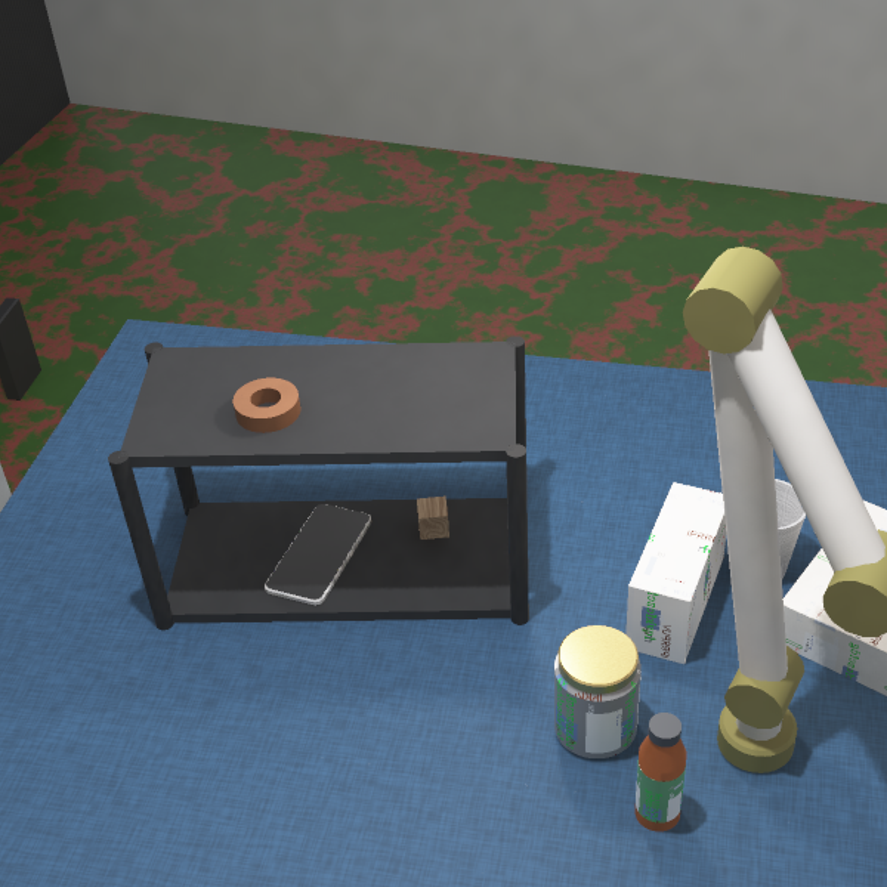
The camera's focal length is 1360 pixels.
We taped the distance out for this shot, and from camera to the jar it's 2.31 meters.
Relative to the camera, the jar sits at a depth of 2.31 meters.
